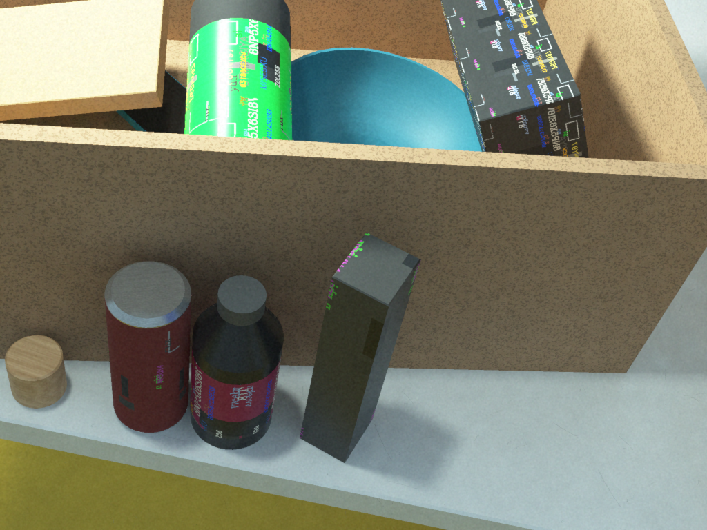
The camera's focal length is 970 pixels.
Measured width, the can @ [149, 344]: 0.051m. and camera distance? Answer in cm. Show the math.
Physical size = 5.1 cm (from the question)
Endpoints: (108, 347), (189, 347)
Size in pixels = 189 - 108 = 81 px
Distance = focal length * physical size / size in pixels = 970 * 5.1 / 81 = 61.1 cm
